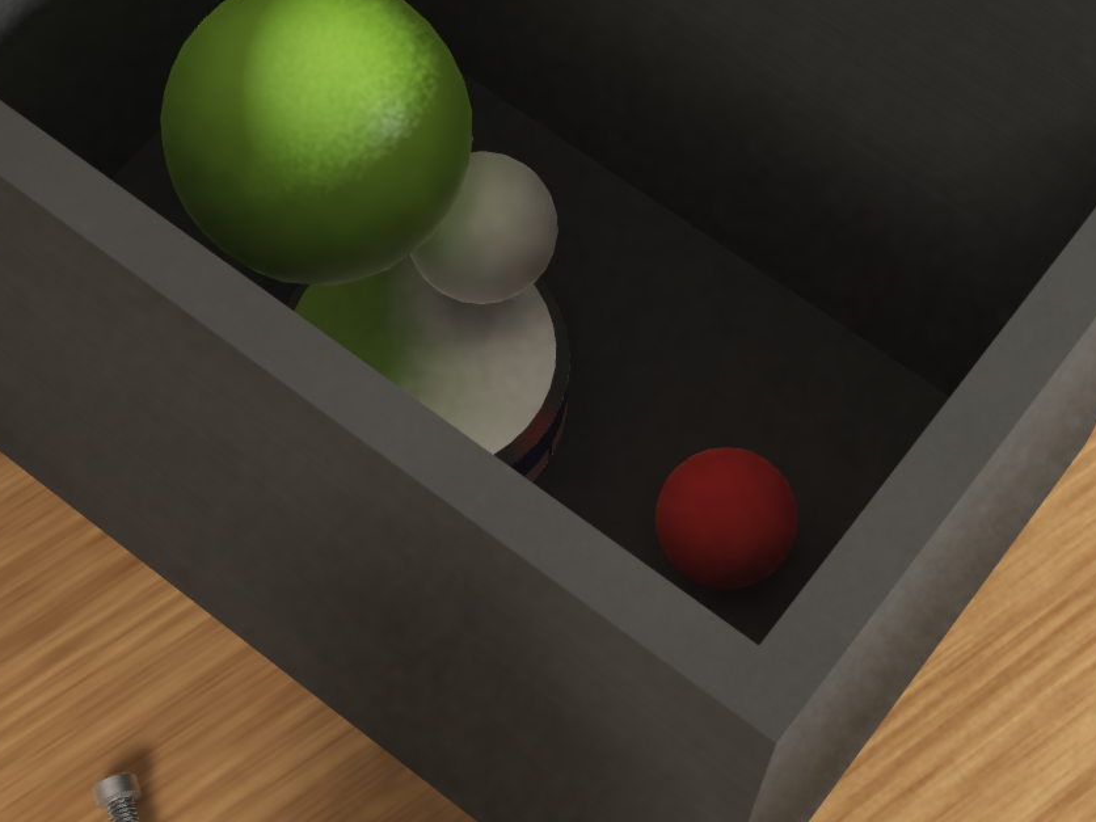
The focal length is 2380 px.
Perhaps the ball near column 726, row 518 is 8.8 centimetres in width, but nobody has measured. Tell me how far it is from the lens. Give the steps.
Physical size ≈ 3.9 cm
Edge pixels: (664, 487), (789, 549)
Size in pixels = √((789 − 664)² + (549 − 487)²) = 140 px
Distance from the camera = focal length × physical size / size in pixels = 2380 × 3.9 / 140 = 66.3 cm
